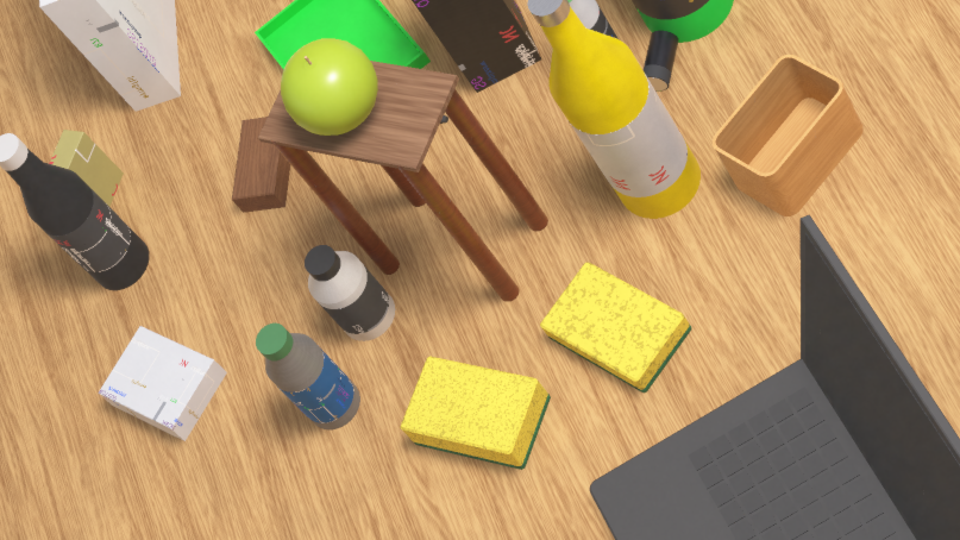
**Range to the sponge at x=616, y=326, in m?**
2.09 m, roughly.

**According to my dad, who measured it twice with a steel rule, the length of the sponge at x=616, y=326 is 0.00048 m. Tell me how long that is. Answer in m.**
It looks closer to 0.11 m, so I'd double-check that 0.00048 m.

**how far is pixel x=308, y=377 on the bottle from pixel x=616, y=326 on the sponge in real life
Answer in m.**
approx 0.27 m

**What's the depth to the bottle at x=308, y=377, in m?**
Estimated at 2.13 m.

